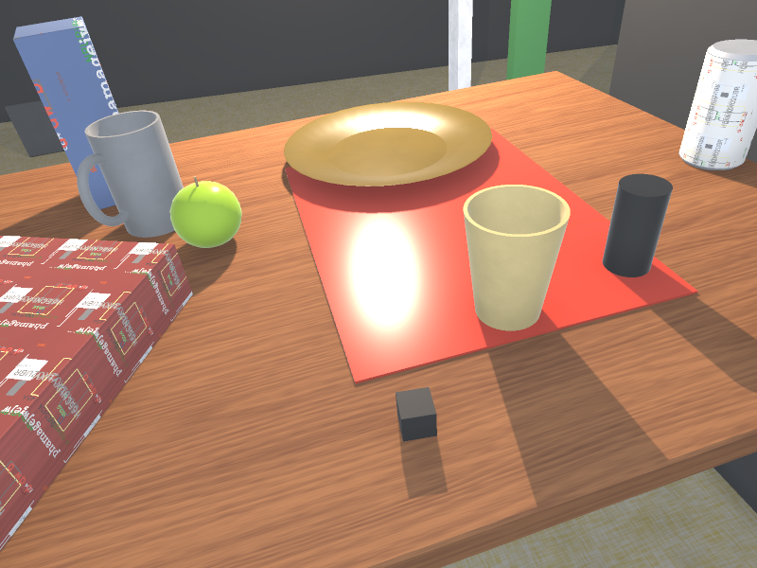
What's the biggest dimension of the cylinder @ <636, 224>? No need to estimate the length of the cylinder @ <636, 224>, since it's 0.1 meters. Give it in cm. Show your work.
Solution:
True size ~ 10.0 cm (as stated)
So the length is 10.0 cm.
